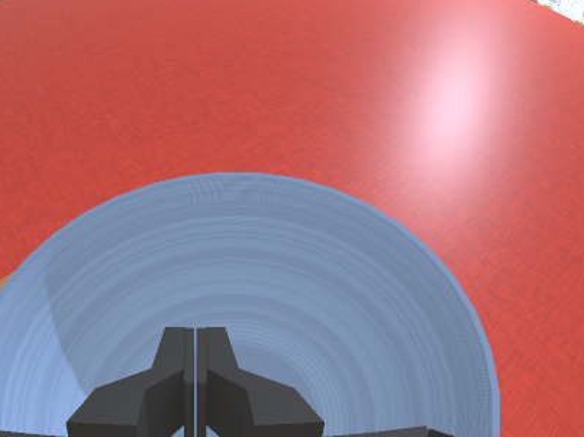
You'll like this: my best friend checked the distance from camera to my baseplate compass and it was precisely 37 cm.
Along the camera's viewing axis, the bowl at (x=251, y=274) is 21.7 cm out.
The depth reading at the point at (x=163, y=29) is 47.1 cm.
